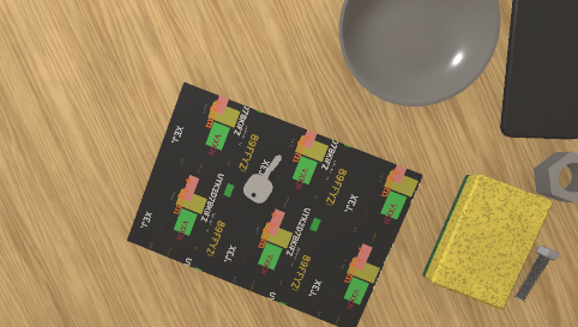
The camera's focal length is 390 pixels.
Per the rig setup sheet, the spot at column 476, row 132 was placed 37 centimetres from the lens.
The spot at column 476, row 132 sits 37 centimetres from the camera.
